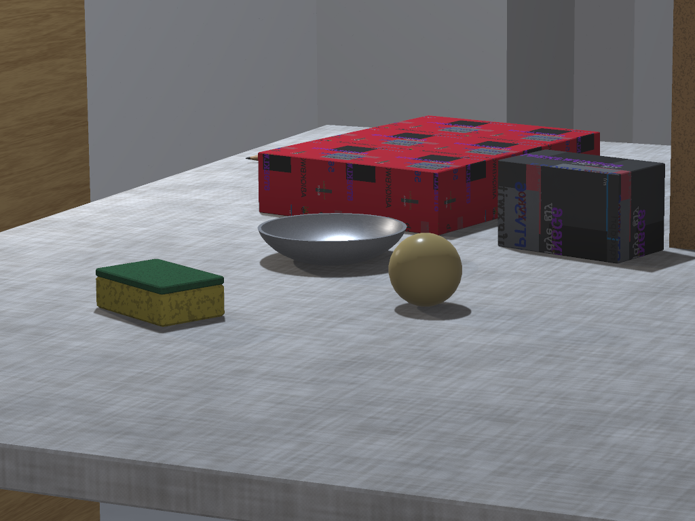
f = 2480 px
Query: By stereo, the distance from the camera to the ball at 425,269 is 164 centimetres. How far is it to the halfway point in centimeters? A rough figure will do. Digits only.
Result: 82
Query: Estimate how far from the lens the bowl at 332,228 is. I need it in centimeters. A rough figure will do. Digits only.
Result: 187
